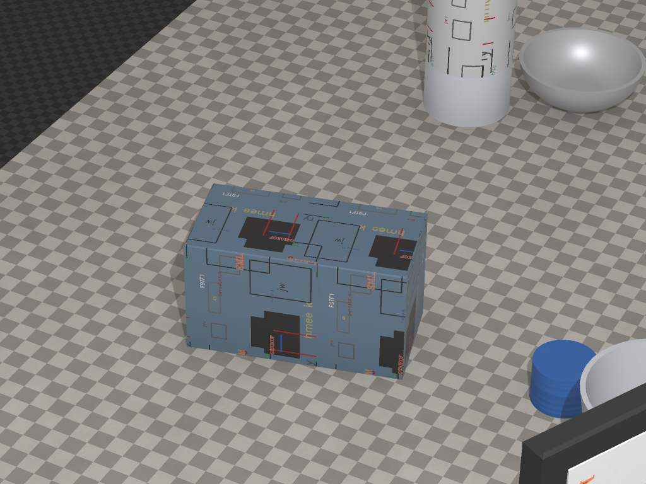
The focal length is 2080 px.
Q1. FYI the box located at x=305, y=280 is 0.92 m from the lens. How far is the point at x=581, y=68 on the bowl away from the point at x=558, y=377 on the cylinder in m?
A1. 0.287

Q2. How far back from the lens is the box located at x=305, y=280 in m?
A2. 0.92

